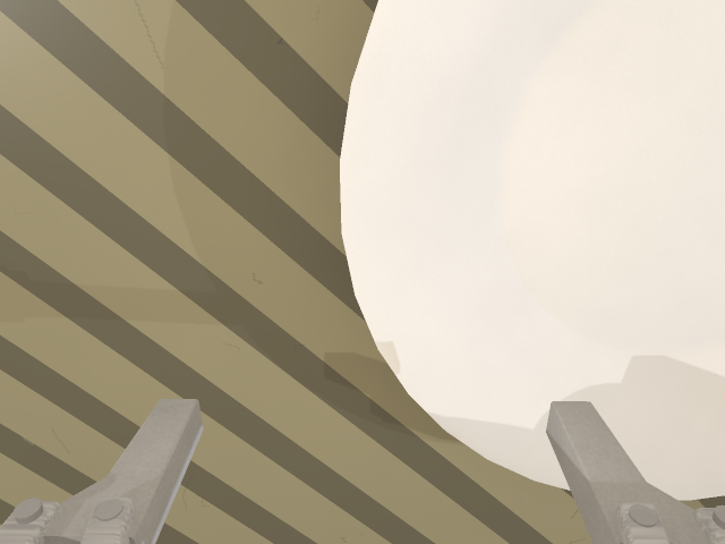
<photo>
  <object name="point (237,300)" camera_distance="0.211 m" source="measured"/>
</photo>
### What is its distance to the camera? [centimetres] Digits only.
21.1

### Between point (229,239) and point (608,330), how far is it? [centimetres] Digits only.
15.3

